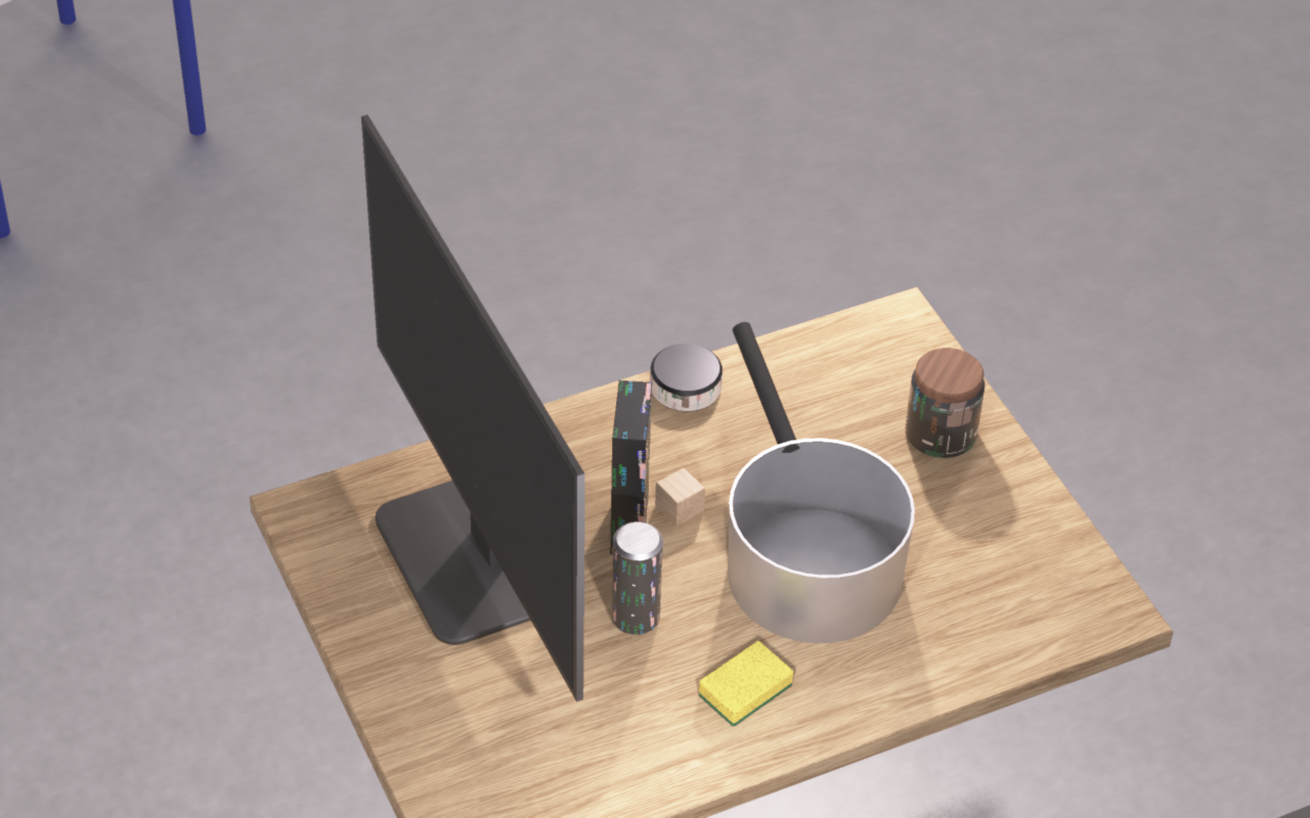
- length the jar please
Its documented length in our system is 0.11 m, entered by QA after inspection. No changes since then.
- 0.11 m end to end.
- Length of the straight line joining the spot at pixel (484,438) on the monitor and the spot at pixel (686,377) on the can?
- I get 0.37 m.
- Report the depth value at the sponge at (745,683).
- 2.59 m.
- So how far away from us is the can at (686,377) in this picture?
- 2.85 m.
